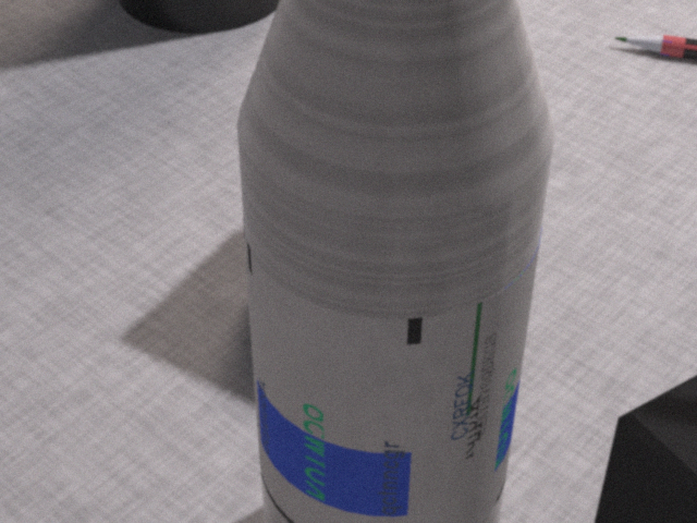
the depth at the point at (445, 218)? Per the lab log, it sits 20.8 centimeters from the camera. 20.8 centimeters
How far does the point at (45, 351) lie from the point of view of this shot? About 37.6 centimeters
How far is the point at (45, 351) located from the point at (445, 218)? About 20.4 centimeters
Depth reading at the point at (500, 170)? About 21 centimeters
